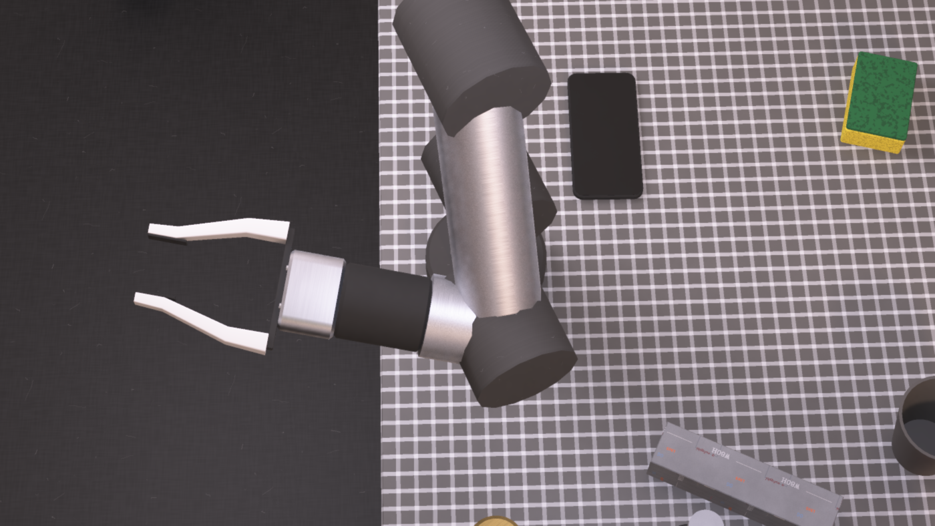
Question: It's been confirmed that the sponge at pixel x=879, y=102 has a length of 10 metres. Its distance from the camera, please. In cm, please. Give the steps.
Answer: 10 metres can't be right, so I'll go by the picture.
Actual size ≈ 10.7 cm
Edges: (871, 148), (887, 57)
Size in the image = √((887 − 871)² + (148 − 57)²) = 92 px
Focal length ≈ 1620 px
Distance = focal length × actual size ÷ size in the image = 1620 × 10.7 ÷ 92 = 188.4 cm
